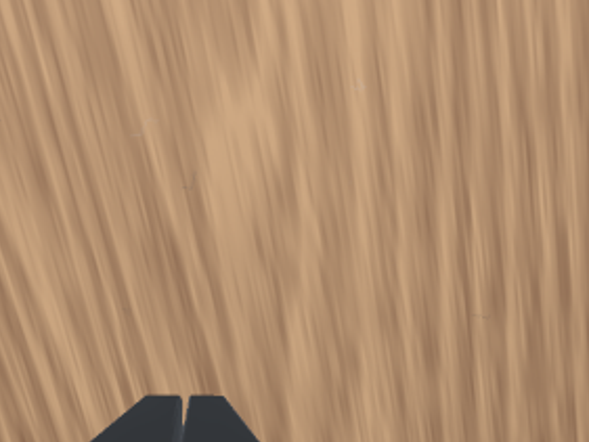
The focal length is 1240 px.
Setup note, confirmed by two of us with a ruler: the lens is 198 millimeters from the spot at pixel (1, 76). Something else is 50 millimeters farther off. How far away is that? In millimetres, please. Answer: That would be 248 millimeters.
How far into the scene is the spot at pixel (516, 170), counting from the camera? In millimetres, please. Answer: Seen from the camera, the spot at pixel (516, 170) lies at a depth of 208 millimeters.
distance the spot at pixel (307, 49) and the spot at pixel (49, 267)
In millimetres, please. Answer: Measured point to point, the spot at pixel (307, 49) and the spot at pixel (49, 267) are 60 millimeters apart.
